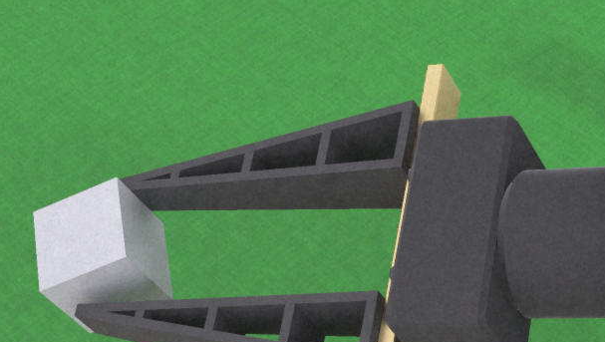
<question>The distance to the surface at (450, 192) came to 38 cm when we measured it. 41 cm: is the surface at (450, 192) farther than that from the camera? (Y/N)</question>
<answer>N.</answer>
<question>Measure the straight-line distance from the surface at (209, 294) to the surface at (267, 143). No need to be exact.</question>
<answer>About 20 cm.</answer>
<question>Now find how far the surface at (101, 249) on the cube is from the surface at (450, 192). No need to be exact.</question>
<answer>About 10 cm.</answer>
